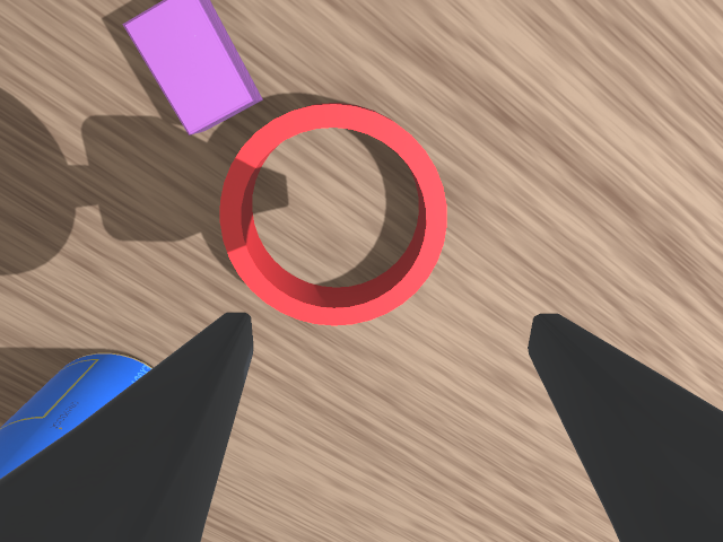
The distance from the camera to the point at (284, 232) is 23 cm.
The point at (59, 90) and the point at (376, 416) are 21 cm apart.
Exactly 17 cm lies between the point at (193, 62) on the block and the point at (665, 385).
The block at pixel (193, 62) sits 17 cm from the camera.
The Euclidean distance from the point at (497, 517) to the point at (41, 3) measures 33 cm.
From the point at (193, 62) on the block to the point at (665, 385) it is 17 cm.
